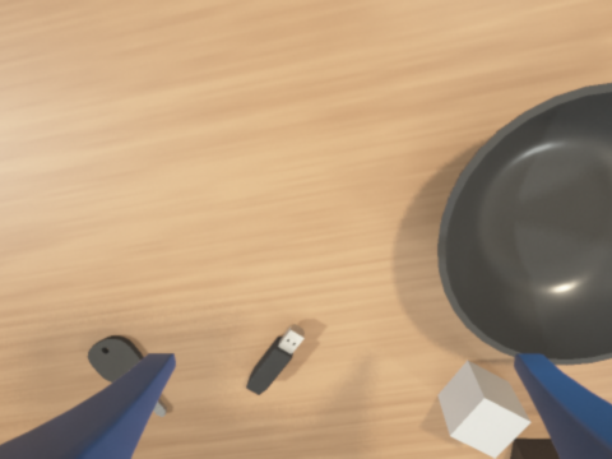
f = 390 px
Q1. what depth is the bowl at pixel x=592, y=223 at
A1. That's 169 mm.

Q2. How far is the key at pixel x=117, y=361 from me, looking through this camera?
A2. It's about 220 mm away.

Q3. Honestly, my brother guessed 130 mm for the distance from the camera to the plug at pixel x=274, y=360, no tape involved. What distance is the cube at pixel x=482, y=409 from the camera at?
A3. I'd estimate 181 mm.

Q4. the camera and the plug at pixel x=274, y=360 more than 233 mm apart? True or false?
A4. False.

